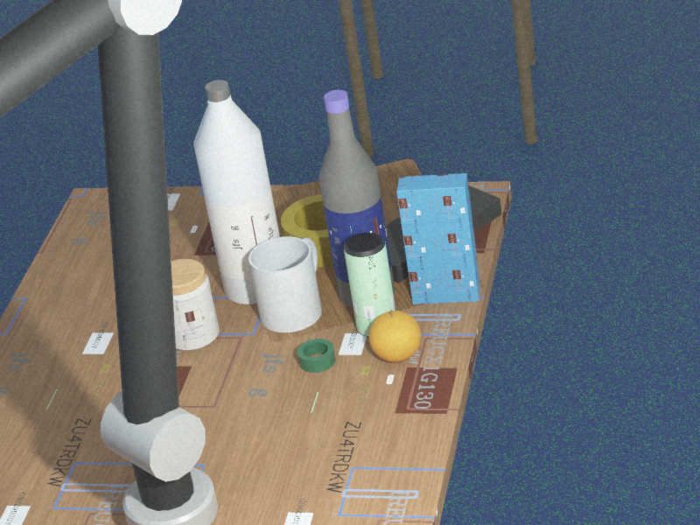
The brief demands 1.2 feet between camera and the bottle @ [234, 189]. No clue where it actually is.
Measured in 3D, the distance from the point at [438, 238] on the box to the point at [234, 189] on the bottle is 0.9 feet.
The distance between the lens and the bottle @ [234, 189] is 8.2 feet.
